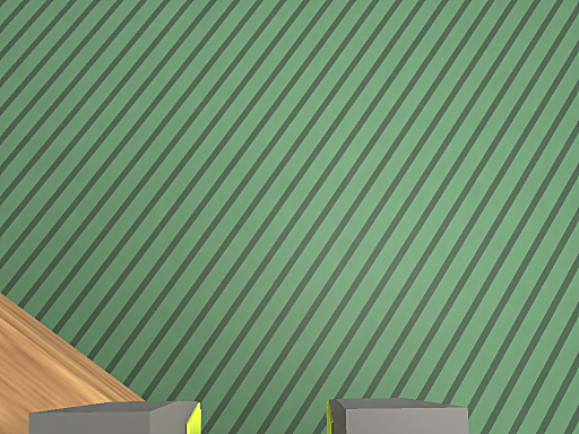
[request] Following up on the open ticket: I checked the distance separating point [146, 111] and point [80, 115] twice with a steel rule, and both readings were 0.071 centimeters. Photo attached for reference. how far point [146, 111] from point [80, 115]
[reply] It looks closer to 14.3 centimeters, so I'd double-check that 0.071 centimeters.
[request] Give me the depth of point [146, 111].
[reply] 95 centimeters
